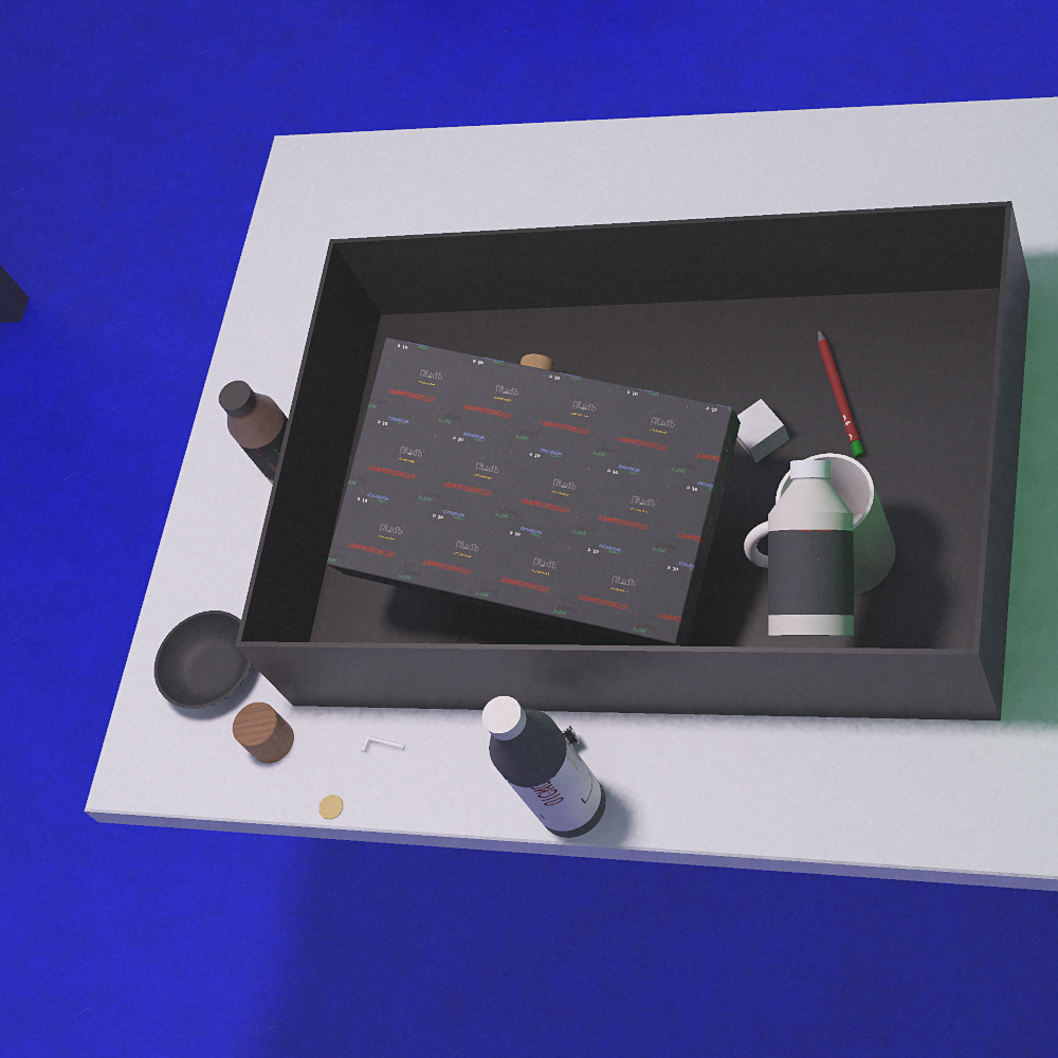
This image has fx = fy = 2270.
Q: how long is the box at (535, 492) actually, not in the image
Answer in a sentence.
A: It's 1 ft long.
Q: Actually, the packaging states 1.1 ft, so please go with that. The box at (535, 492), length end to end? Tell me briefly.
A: 1.1 ft.
